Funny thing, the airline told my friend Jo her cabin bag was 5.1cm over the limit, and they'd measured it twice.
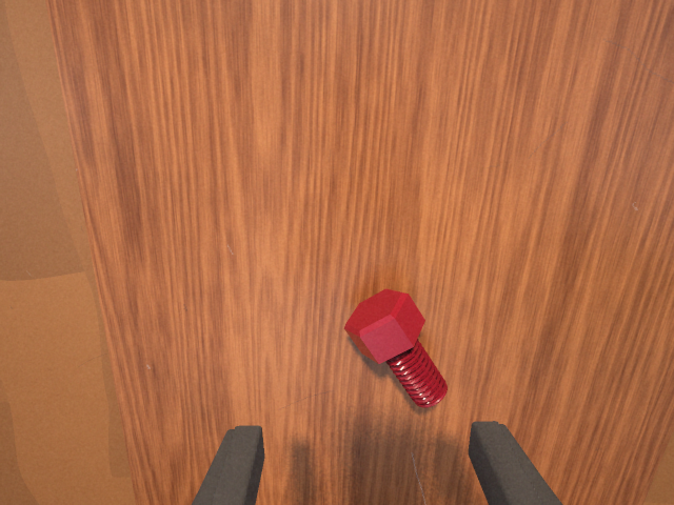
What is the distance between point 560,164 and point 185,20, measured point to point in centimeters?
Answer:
About 14cm, straight-line.
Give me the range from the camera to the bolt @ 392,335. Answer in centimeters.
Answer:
About 13.6cm from the camera.
